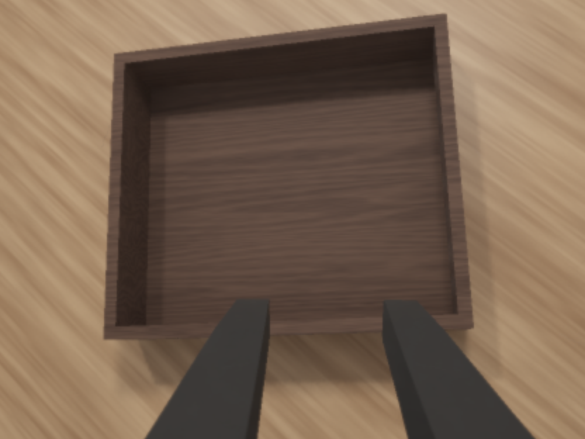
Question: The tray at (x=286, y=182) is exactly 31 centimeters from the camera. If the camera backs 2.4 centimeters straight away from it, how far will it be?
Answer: 33.4 centimeters

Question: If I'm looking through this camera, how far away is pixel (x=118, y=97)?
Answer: roughly 30.1 centimeters

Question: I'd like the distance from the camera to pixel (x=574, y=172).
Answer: roughly 28.6 centimeters

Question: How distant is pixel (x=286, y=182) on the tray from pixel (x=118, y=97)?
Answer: roughly 9.3 centimeters

